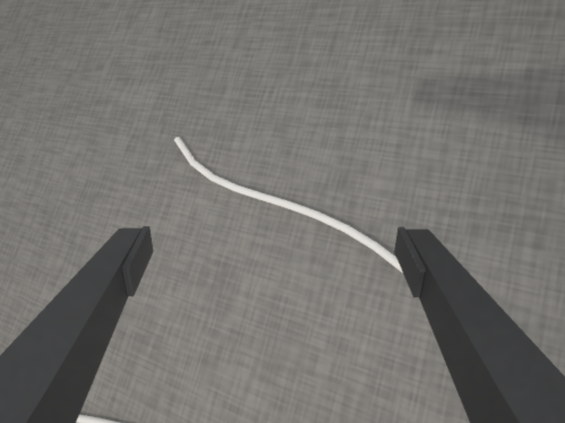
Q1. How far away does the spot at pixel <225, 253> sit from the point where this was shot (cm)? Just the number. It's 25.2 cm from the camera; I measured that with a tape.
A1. 25.2

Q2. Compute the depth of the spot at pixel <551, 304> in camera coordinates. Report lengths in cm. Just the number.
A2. 18.9

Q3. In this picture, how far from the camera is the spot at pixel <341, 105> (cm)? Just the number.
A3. 24.9

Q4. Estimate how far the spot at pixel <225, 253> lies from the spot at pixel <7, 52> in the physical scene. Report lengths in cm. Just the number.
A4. 30.9

